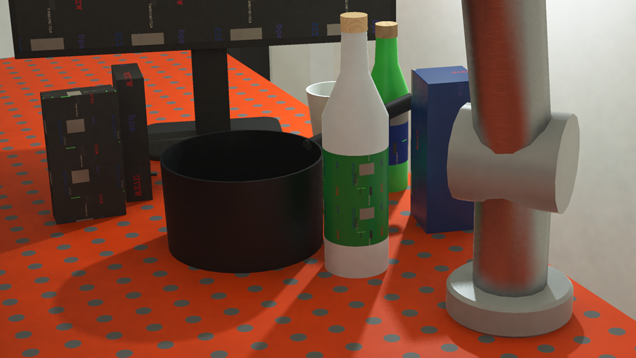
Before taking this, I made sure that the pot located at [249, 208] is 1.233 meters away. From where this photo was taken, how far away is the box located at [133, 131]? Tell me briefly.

1.44 meters from the camera.

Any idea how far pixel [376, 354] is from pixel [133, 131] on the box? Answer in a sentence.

I get 0.509 meters.

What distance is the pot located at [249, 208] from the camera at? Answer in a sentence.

You said it's 1.233 meters.

